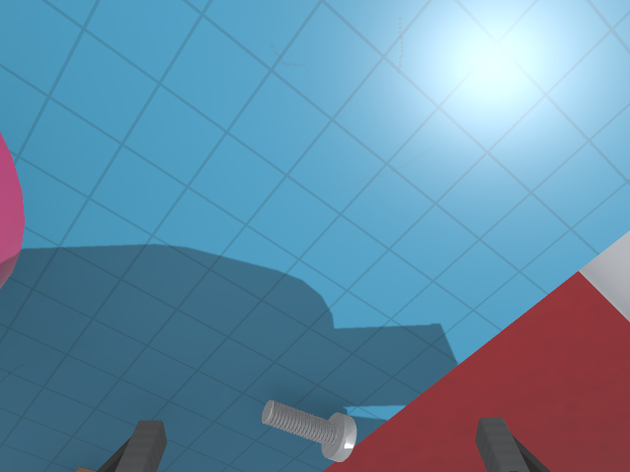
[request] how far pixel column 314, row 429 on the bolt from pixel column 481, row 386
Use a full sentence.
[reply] The vector from pixel column 314, row 429 on the bolt to pixel column 481, row 386 has a length of 48.9 inches.
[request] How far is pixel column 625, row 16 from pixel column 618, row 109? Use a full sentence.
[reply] Pixel column 625, row 16 and pixel column 618, row 109 are 0.6 inches apart.
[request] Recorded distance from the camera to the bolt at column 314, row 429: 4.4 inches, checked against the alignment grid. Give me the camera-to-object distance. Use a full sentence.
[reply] The camera depth at the bolt at column 314, row 429 is 4.4 inches.
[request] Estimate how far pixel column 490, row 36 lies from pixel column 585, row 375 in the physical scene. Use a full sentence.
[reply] As the crow flies, pixel column 585, row 375 to pixel column 490, row 36 is 55.1 inches.
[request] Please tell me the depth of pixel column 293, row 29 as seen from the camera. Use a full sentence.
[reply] The depth of pixel column 293, row 29 is 2.9 inches.
